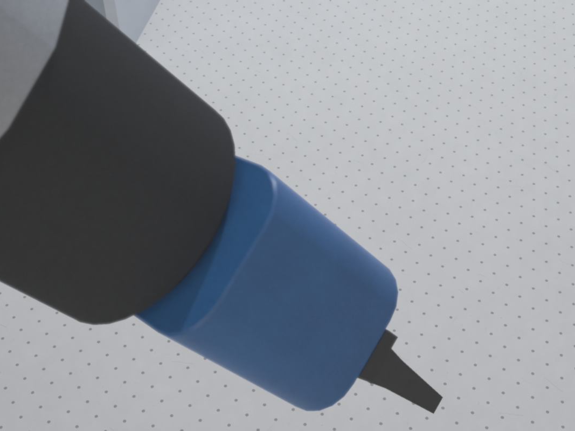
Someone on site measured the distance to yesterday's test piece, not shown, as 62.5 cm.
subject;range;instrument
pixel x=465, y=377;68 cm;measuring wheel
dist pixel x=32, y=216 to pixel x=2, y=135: 2.3 cm
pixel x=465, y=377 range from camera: 68 cm
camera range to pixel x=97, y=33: 21.9 cm
